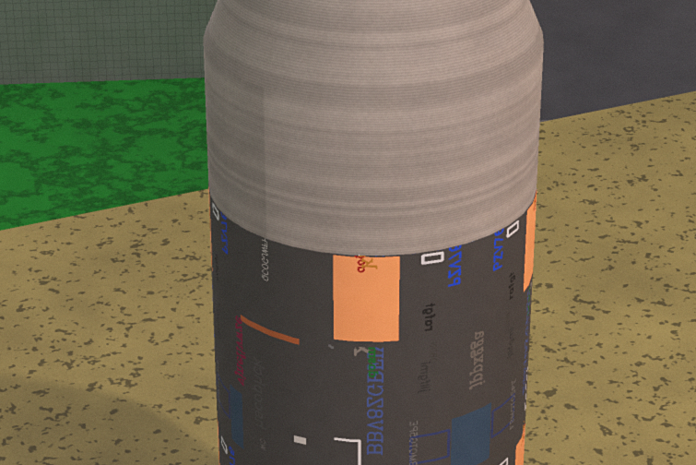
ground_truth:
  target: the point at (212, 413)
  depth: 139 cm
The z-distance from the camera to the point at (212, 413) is 139 cm.
